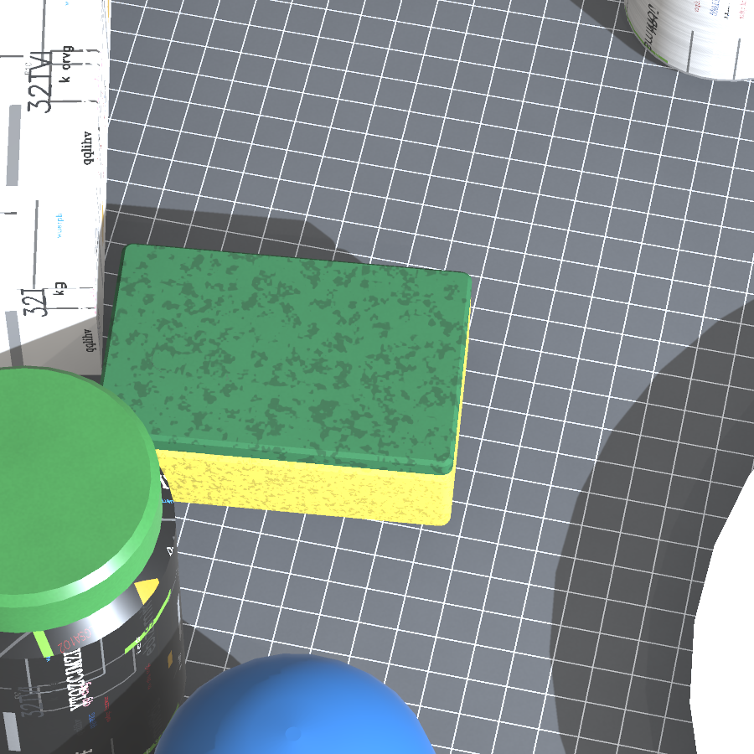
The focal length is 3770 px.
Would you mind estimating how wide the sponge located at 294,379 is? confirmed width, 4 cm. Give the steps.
True span: about 4.0 cm, as given
Answer: 4.0 cm
